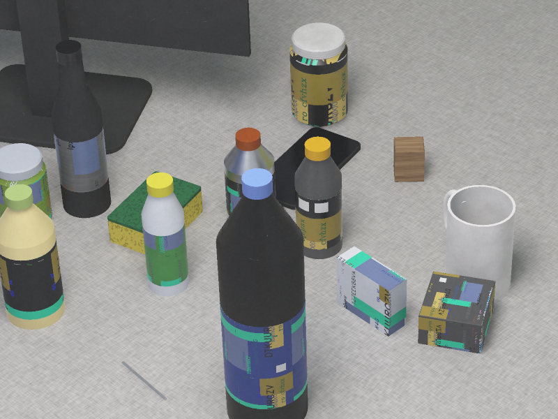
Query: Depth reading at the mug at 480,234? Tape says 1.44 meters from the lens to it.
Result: 1.44 meters
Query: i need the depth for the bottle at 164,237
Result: about 1.46 meters
